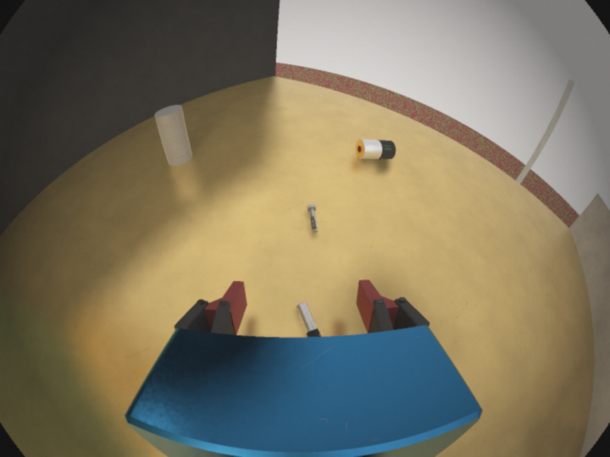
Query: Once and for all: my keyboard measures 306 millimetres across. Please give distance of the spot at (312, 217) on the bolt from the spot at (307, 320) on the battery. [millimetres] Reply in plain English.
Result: Straight-line distance, the spot at (312, 217) on the bolt to the spot at (307, 320) on the battery: 116 millimetres.
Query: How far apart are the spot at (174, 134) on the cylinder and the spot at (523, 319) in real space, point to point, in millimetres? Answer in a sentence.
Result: Going straight from the spot at (174, 134) on the cylinder to the spot at (523, 319) covers 547 millimetres.
